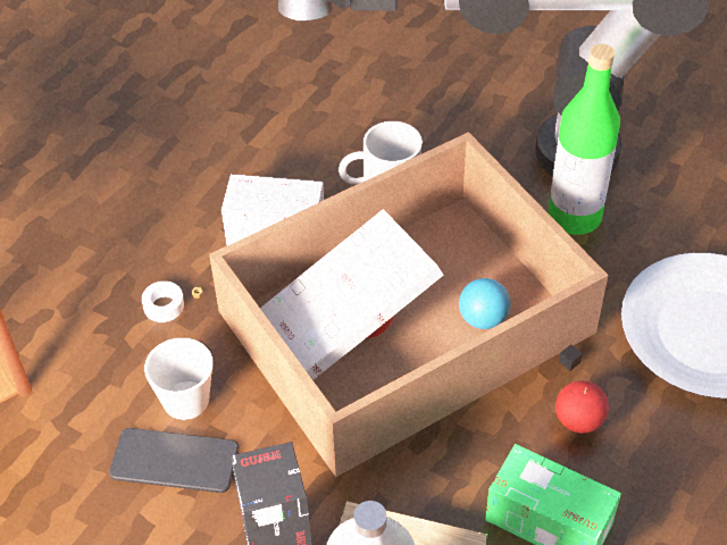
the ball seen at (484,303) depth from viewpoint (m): 1.63
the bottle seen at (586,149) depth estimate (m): 1.66
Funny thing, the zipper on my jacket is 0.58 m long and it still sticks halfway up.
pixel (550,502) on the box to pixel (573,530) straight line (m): 0.04
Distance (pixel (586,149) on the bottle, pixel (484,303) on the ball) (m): 0.24
